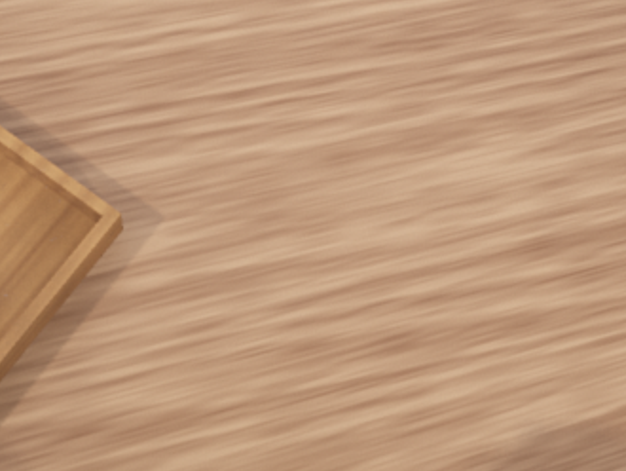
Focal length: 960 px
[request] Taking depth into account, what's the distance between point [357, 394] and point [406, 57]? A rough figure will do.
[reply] 11 centimetres
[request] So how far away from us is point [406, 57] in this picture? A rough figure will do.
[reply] 31 centimetres
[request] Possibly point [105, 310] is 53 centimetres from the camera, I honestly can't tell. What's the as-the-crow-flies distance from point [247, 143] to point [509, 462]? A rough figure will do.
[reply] 12 centimetres
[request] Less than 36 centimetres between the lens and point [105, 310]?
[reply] yes
